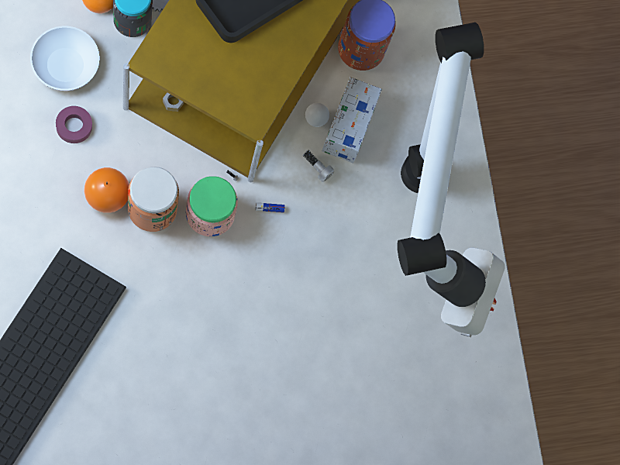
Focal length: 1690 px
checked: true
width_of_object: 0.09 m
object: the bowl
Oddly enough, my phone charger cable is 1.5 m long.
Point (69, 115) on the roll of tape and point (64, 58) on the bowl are 0.09 m apart.
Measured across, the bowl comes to 0.09 m.
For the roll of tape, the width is 0.05 m.
